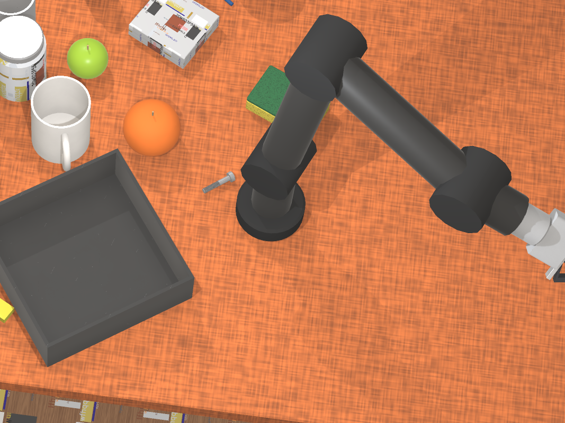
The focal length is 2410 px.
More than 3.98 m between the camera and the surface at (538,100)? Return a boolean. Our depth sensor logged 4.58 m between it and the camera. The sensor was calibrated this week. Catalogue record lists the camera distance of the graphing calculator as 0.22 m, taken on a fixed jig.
true
